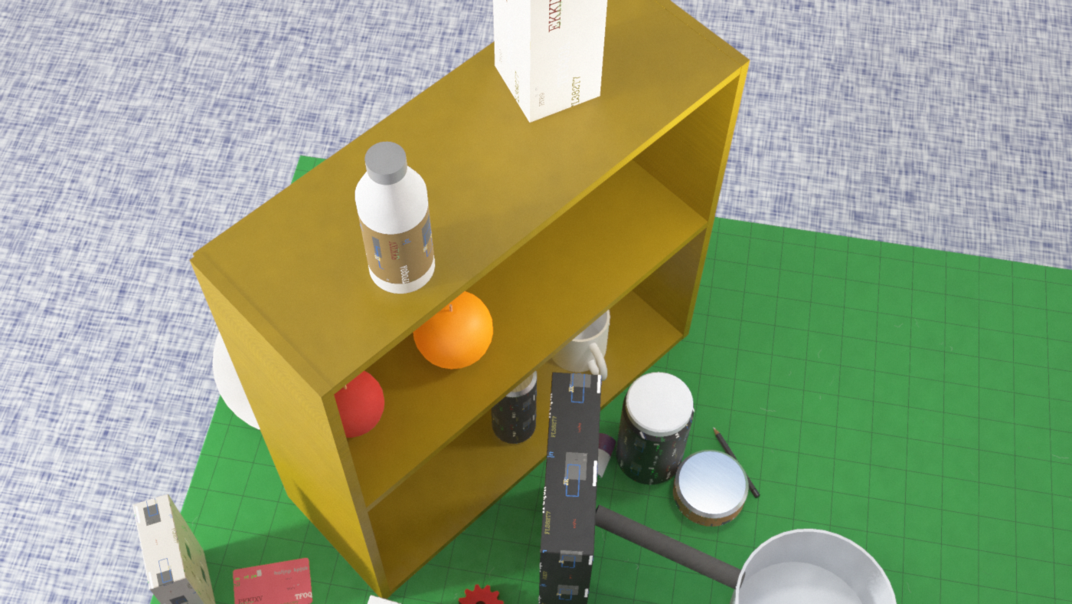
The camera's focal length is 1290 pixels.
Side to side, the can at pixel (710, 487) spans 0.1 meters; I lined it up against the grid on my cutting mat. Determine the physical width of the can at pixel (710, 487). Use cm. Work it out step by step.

True span ≈ 10.0 cm (from the question)
There's nothing to calculate: the width is 10.0 cm.
